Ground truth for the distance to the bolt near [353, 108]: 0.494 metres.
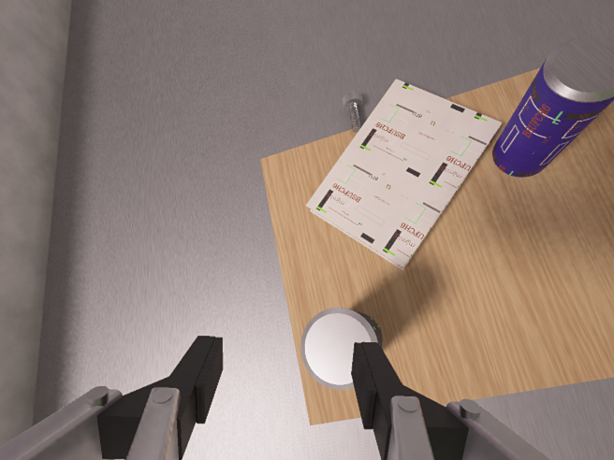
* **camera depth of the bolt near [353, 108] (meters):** 0.494
